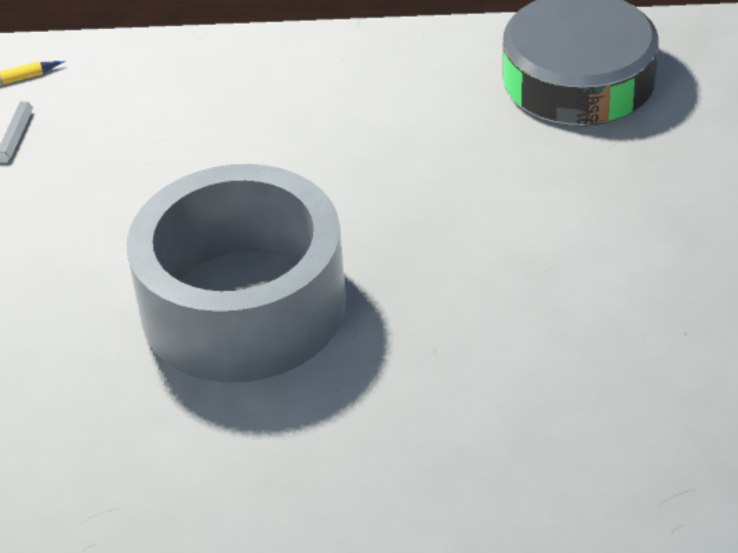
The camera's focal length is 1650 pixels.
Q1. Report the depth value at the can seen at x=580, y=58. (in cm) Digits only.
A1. 88.1

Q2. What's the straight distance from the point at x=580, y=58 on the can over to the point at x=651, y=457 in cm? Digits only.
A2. 24.6

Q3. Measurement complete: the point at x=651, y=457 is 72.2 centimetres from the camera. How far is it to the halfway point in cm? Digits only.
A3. 36.1

